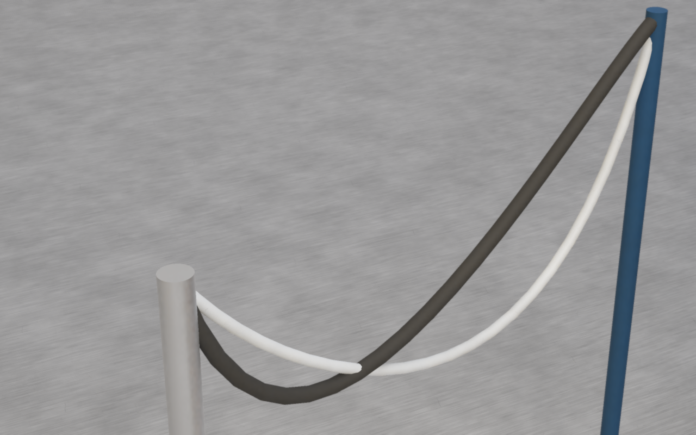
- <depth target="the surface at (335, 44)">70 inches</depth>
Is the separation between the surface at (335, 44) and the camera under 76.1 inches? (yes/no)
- yes
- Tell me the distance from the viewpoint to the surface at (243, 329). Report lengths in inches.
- 22.5 inches from the camera.
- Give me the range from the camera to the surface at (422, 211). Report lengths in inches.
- The camera is 51 inches from the surface at (422, 211).
